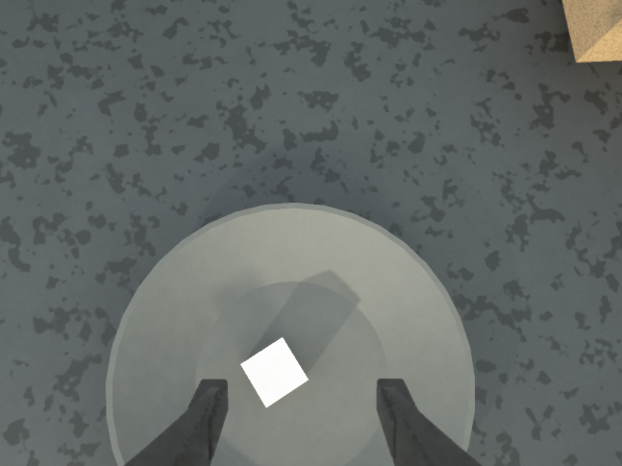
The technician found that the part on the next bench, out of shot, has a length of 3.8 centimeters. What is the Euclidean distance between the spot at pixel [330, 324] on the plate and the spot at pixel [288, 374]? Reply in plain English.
Around 4 centimeters.
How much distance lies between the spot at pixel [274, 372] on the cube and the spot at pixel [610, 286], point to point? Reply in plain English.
Around 19.4 centimeters, point to point.
